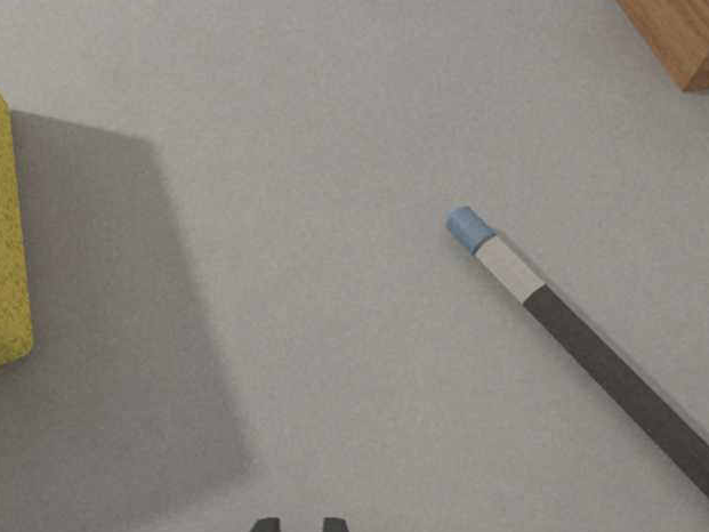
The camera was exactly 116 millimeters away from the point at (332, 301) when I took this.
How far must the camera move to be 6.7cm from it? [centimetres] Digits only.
4.9
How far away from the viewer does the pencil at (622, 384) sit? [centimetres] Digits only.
9.8
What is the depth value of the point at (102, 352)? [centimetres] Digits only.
10.9
